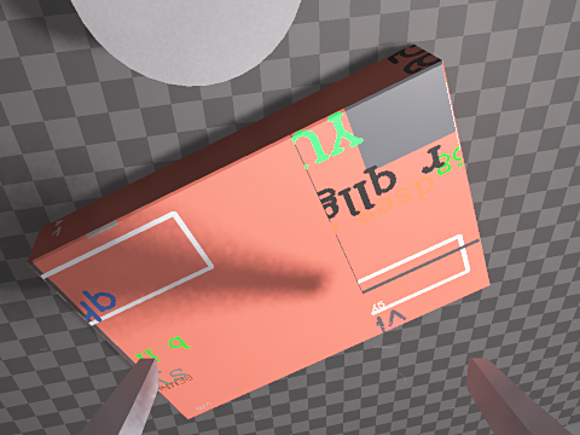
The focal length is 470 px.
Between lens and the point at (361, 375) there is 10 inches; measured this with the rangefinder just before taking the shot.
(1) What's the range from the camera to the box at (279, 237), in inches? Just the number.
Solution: 6.5
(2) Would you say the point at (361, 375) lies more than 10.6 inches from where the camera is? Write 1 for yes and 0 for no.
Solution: 0
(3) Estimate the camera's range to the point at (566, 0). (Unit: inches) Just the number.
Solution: 6.4
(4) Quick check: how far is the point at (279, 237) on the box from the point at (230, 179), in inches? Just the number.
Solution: 1.2
